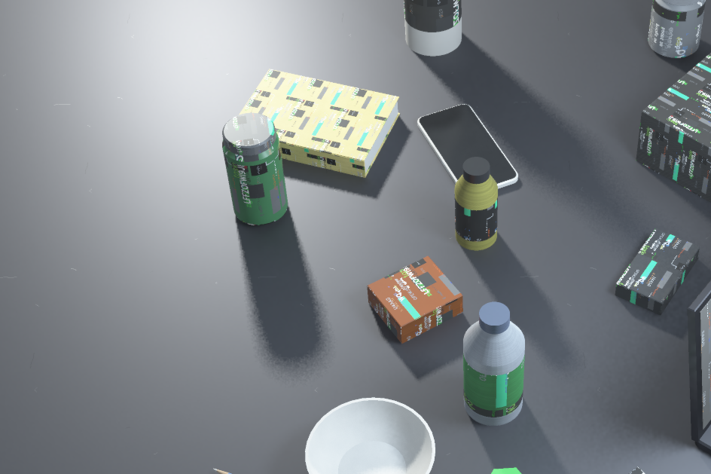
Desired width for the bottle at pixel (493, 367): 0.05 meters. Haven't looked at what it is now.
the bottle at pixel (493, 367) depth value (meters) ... 1.32
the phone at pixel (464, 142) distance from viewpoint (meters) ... 1.68
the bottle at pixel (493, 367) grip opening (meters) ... 0.06
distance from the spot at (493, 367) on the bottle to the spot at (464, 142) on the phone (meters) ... 0.43
